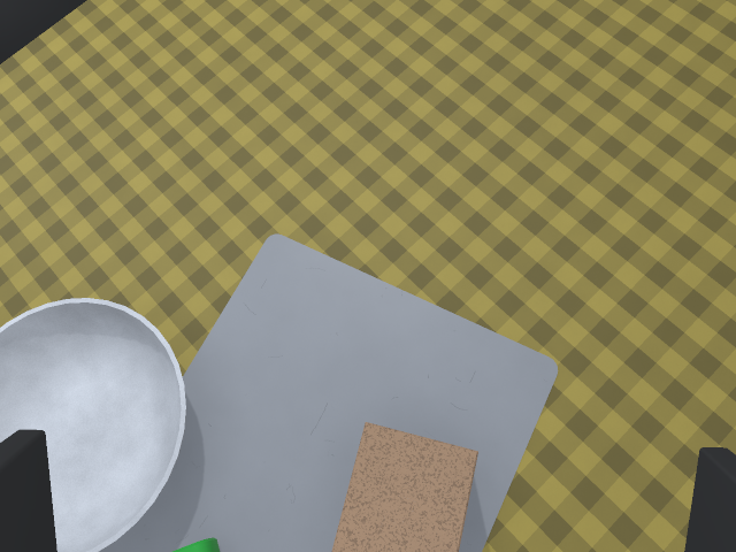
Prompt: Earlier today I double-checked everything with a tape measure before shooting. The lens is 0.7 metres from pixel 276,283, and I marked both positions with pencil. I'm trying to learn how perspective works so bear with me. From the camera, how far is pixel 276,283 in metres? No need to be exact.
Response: 0.7 metres

